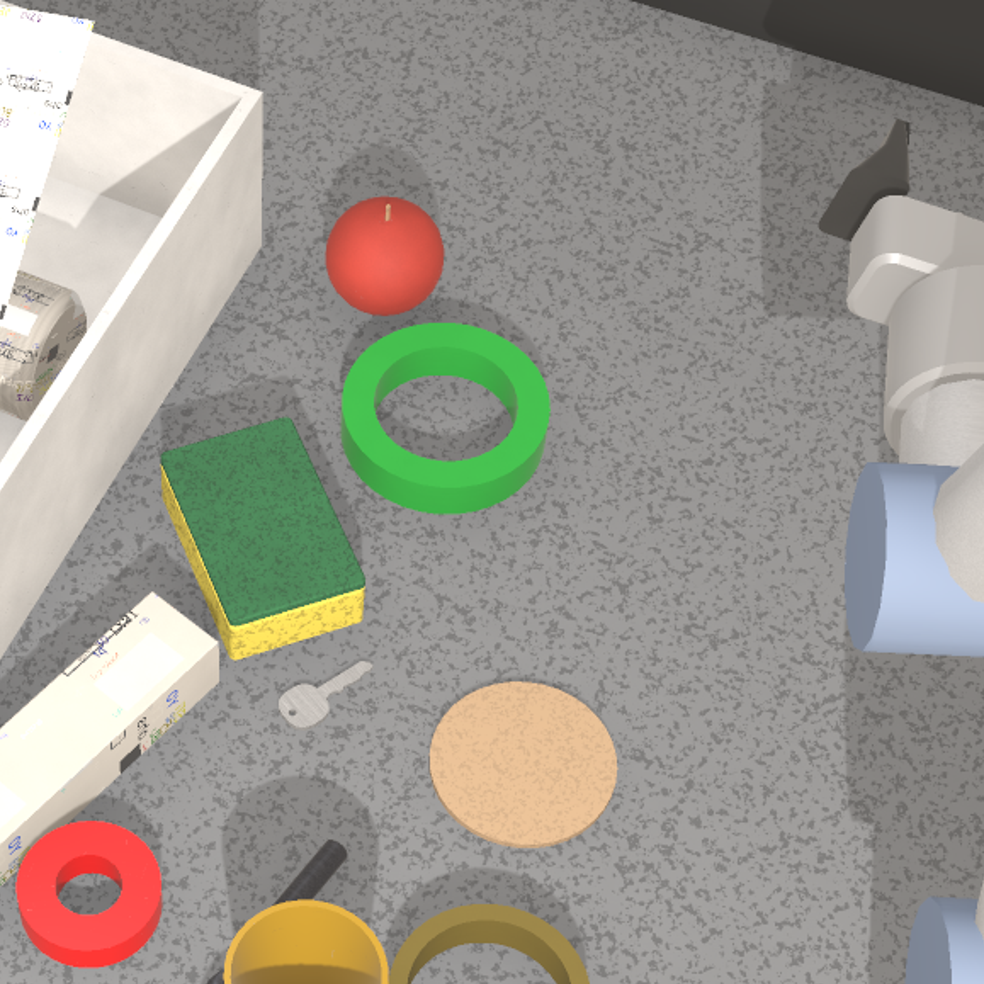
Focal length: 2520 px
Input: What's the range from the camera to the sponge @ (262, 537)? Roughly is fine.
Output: 127 cm.
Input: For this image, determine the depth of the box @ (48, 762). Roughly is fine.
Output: 120 cm.
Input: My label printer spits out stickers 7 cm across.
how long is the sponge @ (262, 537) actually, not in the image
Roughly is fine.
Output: 12 cm.
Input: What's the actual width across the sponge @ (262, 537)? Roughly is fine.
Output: 8 cm.
